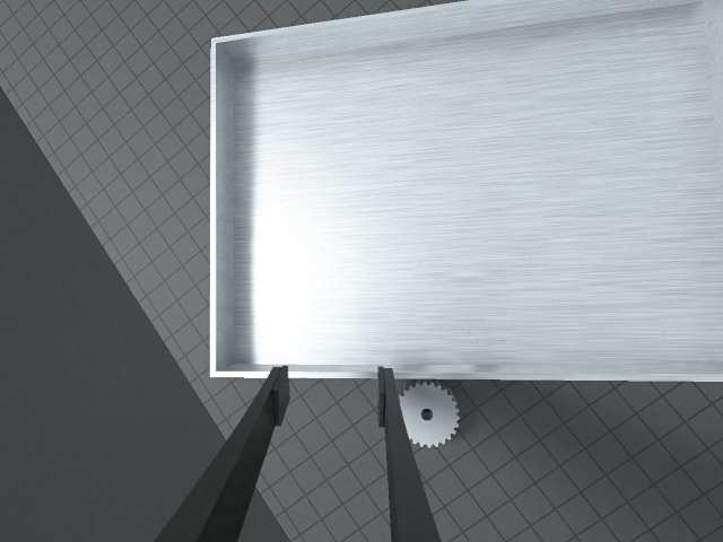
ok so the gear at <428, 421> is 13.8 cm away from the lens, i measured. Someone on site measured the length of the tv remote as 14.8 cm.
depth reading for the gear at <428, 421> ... 13.8 cm.
